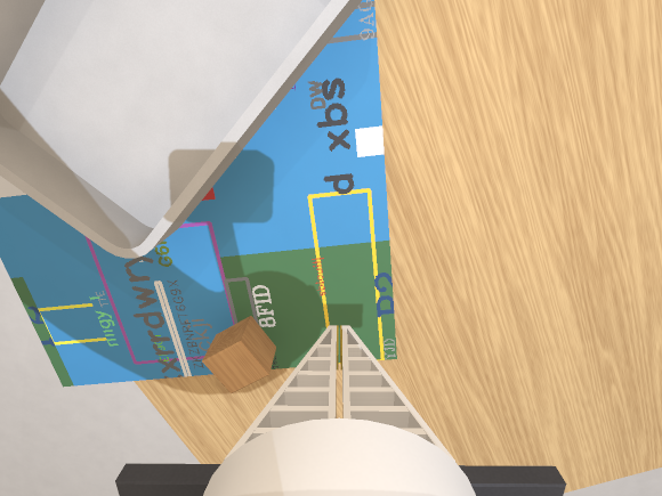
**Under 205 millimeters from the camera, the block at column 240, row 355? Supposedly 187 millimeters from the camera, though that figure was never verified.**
No.

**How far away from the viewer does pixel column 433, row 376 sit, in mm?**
Estimated at 293 millimeters.

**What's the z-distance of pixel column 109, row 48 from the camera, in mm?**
About 206 millimeters from the camera.

